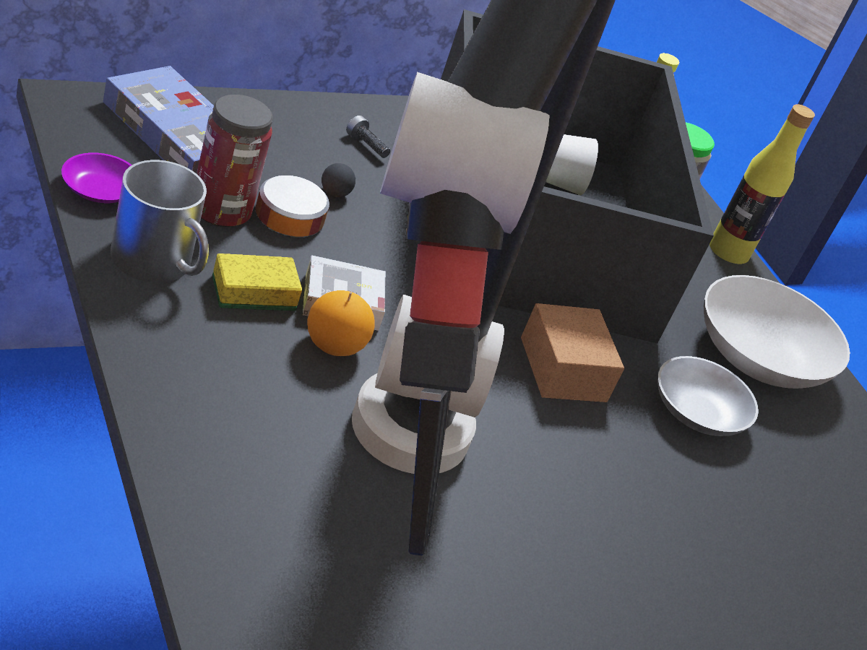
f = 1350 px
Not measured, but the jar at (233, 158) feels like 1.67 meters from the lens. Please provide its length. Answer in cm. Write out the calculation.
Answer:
Distance from the camera ≈ 155.7 cm
Endpoints: (215, 225), (247, 96)
Apparent size = √((247 - 215)² + (225 - 96)²) = 133 px
Actual size = distance from the camera · apparent size / focal length = 155.7 · 133 / 1350 = 15.3 cm
